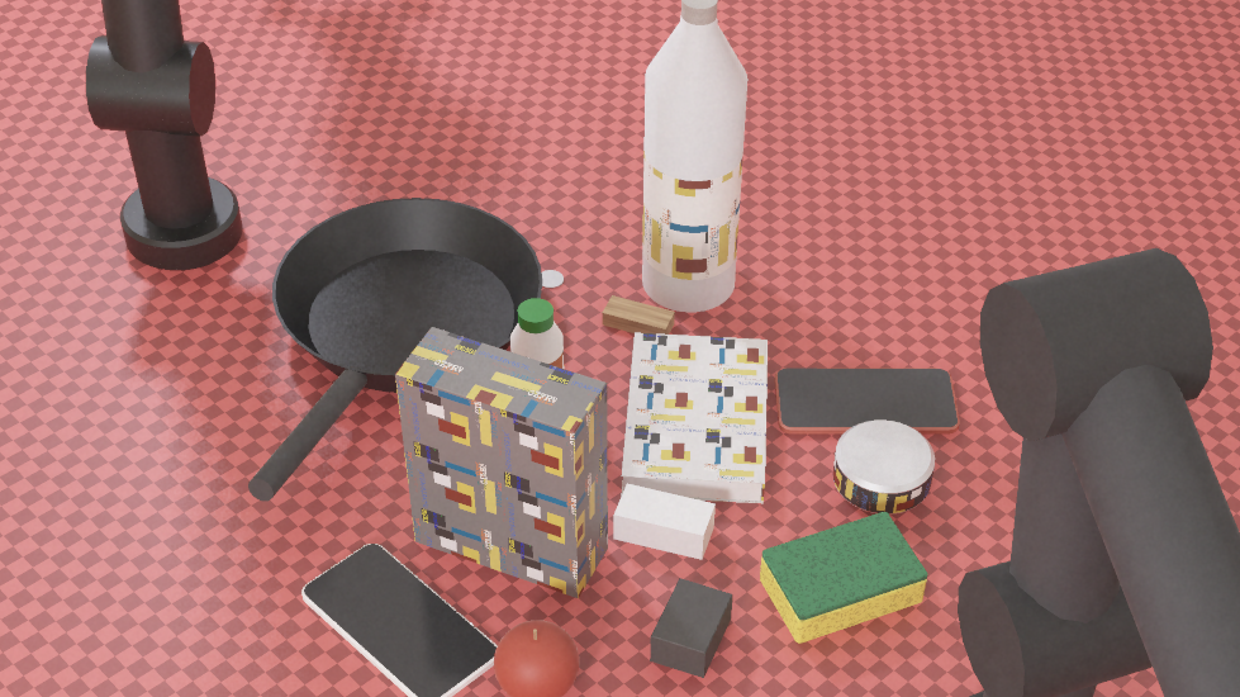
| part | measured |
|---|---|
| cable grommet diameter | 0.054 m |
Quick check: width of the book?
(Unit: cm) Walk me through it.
Distance from the camera ≈ 159.4 cm
Endpoints: (627, 414), (765, 421)
Apparent size = √((765 - 627)² + (421 - 414)²) = 138 px
Focal length ≈ 1850 px
Actual size = distance from the camera · apparent size / focal length = 159.4 · 138 / 1850 = 11.9 cm
